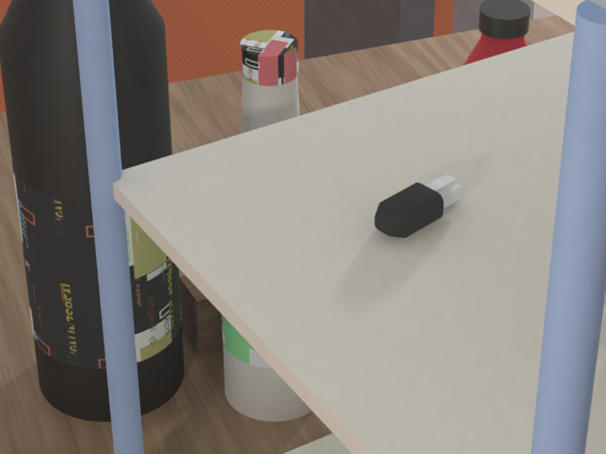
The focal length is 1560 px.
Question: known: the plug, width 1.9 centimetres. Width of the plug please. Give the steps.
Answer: Real span = 1.9 cm (as stated)
No estimate is needed, so the answer is 1.9 cm.
